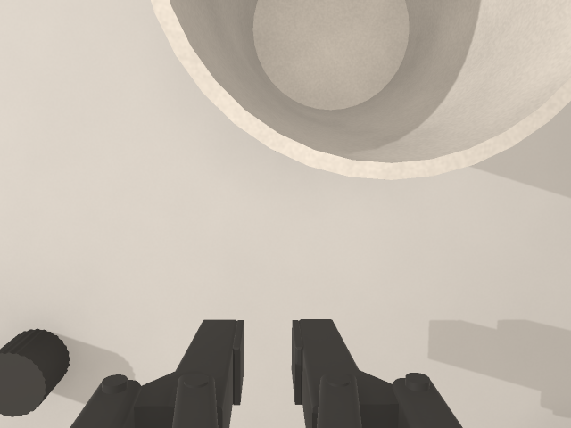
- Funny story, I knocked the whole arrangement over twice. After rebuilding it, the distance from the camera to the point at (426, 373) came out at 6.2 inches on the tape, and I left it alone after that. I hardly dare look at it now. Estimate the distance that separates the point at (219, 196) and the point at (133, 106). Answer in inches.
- Straight line: 1.4 inches.
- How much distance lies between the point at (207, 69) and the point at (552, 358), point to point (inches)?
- 5.8 inches
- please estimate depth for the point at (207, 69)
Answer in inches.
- Depth: 2.6 inches.
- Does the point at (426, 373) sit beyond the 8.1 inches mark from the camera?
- no
